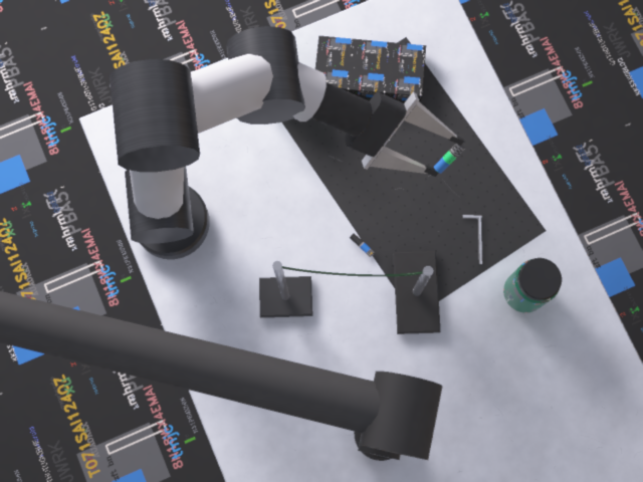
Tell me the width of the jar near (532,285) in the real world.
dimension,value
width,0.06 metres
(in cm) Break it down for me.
Actual span ≈ 6.0 cm (given)
No estimate is needed, so the answer is 6.0 cm.
